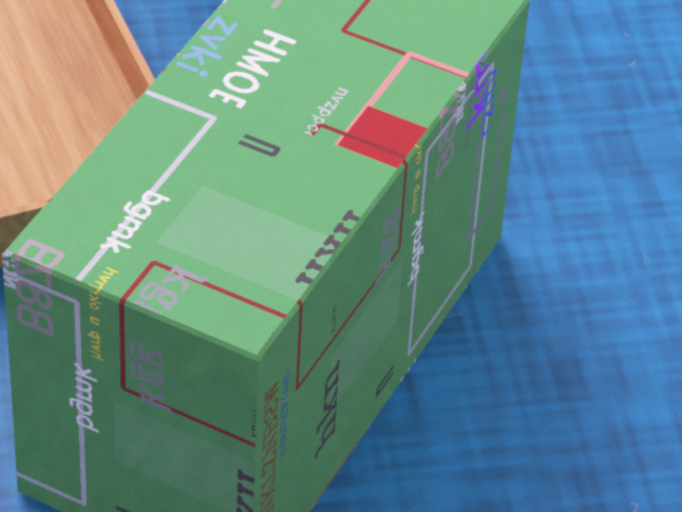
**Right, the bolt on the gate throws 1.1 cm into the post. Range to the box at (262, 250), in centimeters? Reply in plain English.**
Roughly 56.1 centimeters from the viewpoint.

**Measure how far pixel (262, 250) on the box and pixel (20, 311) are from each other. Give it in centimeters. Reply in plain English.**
Estimated: 5.3 centimeters.

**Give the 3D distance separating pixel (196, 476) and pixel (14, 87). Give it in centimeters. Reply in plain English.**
Estimated: 16.6 centimeters.

